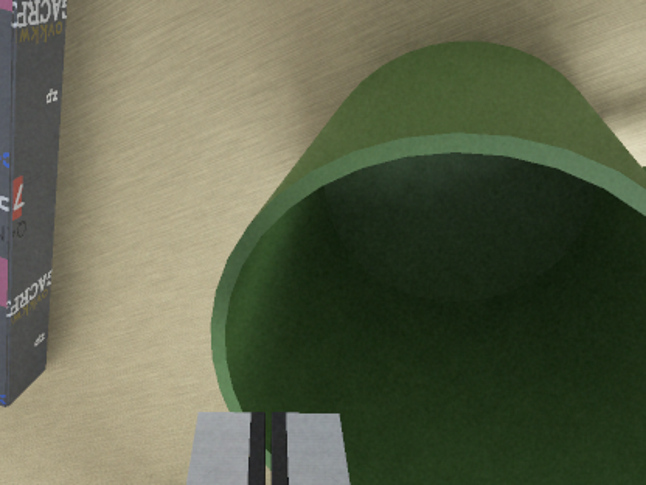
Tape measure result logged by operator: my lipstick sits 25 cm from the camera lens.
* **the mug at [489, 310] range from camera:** 21 cm
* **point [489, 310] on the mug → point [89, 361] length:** 18 cm
